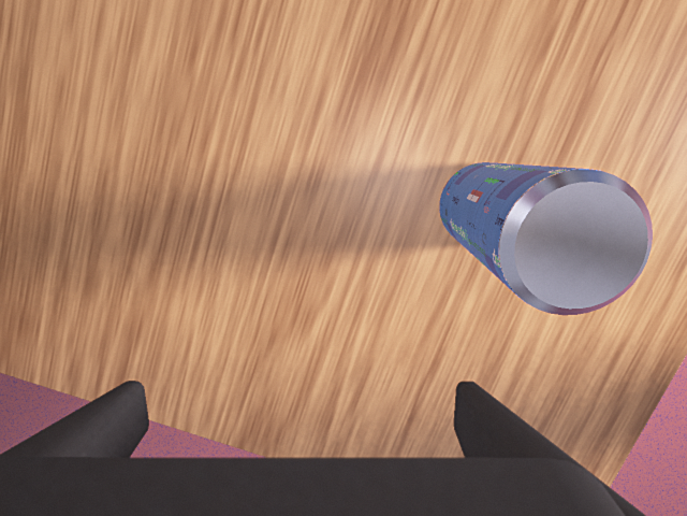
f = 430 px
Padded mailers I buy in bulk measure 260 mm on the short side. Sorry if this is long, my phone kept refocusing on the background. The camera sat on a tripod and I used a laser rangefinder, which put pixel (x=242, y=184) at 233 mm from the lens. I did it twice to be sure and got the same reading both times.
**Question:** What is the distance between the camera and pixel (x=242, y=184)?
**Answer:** 233 mm

